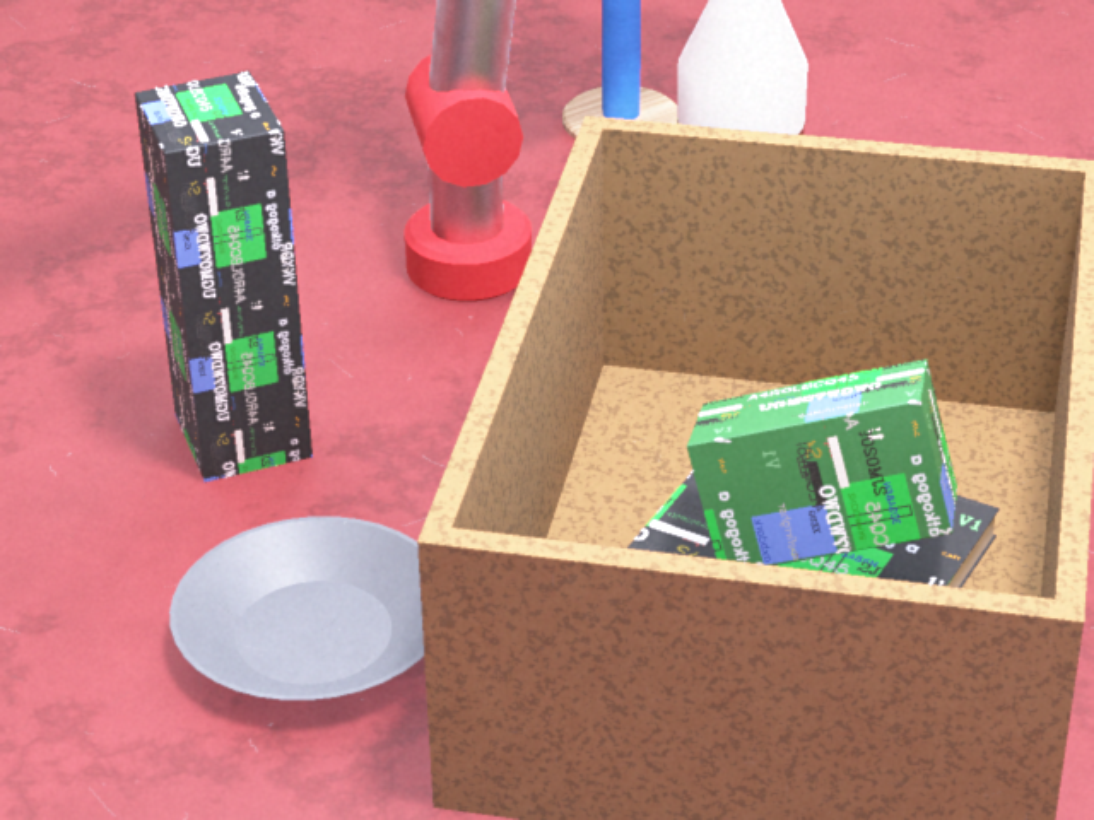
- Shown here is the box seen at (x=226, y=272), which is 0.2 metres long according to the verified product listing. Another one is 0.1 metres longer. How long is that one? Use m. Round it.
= 0.3
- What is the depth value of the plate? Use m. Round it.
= 1.2
